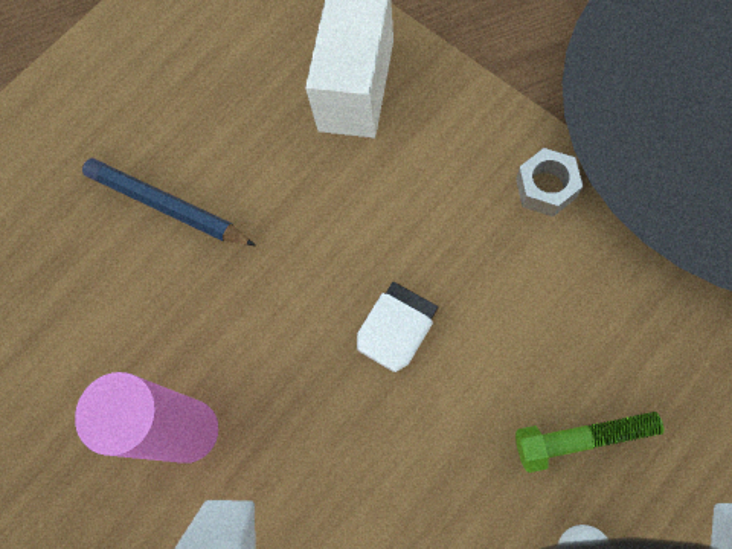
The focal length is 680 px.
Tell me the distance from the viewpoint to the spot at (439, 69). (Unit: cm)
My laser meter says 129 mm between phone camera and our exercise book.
35.2 cm
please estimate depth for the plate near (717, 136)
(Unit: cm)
32.5 cm
